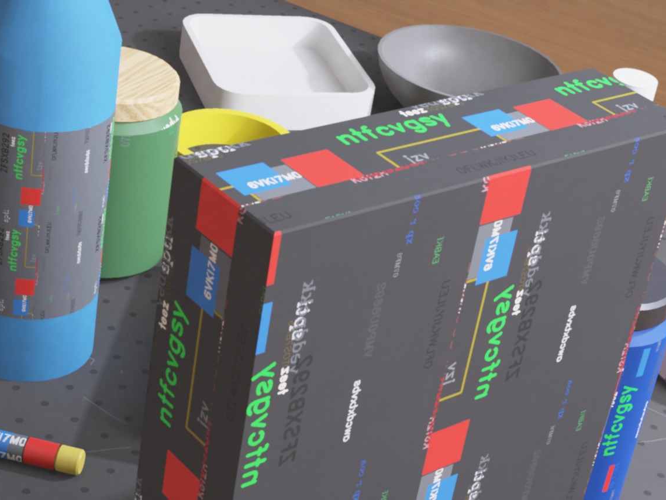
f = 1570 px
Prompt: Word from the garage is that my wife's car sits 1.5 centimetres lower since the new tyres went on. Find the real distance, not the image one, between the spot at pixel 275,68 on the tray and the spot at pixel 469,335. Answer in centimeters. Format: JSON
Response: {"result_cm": 71.1}

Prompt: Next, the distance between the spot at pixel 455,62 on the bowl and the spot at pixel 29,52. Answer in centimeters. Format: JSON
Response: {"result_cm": 57.4}

